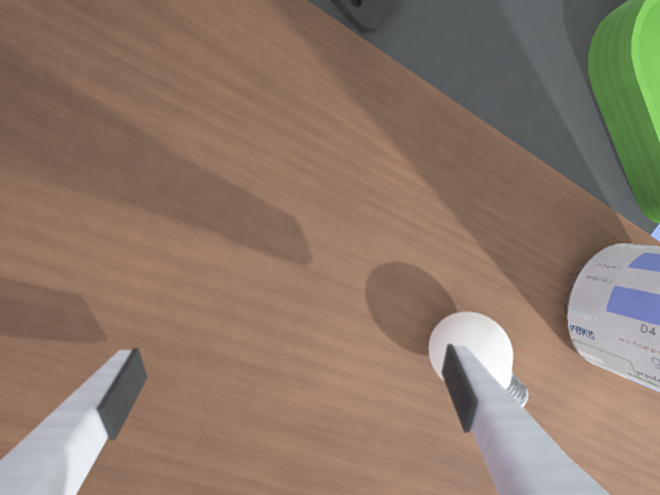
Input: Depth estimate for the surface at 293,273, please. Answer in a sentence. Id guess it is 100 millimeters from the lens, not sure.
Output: Measured from the camera, the surface at 293,273 is 121 millimeters away.
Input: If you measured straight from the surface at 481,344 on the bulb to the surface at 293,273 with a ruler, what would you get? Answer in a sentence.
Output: Taking depth into account, the surface at 481,344 on the bulb and the surface at 293,273 are 63 millimeters apart.
